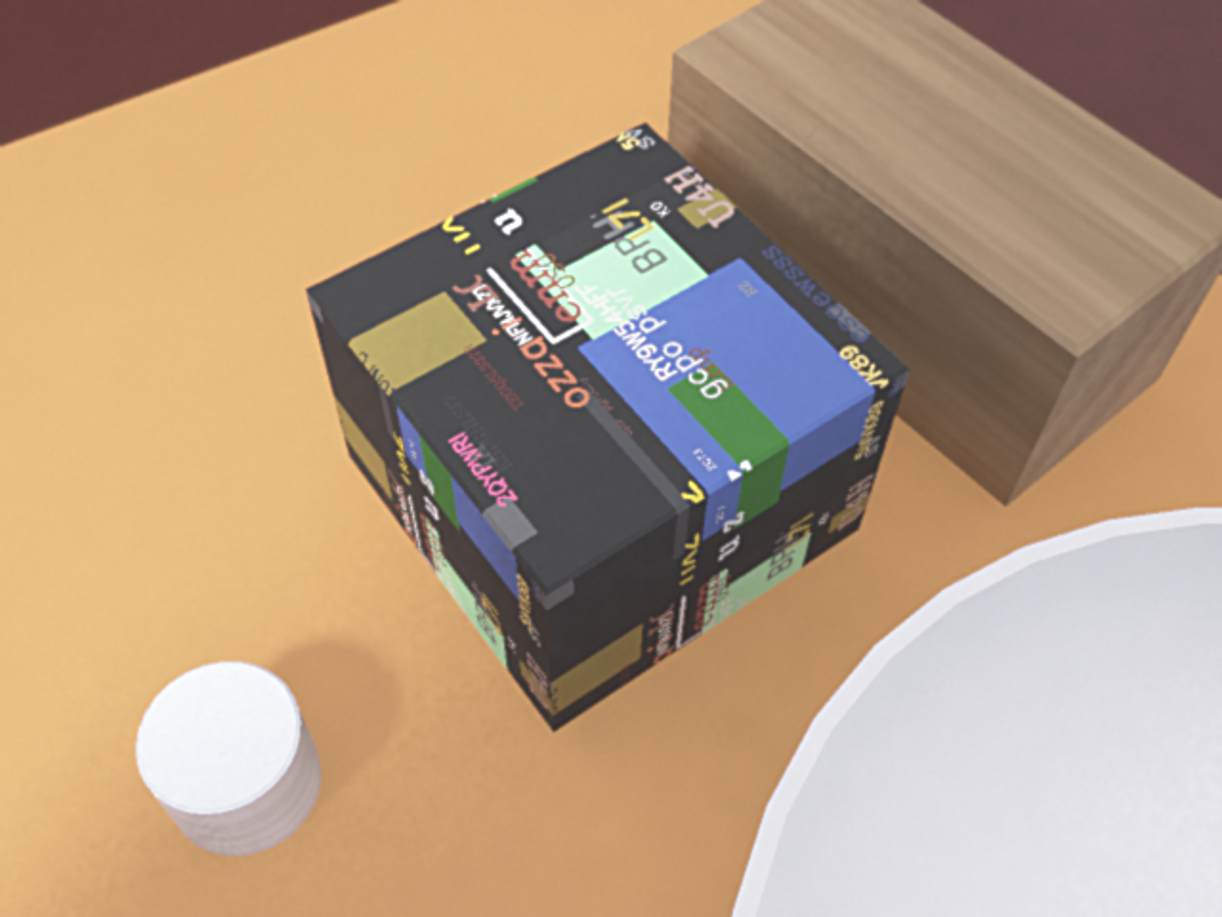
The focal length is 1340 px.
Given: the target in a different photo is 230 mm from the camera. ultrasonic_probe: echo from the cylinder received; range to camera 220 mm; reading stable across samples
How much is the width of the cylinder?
25 mm.
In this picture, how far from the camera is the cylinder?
220 mm.
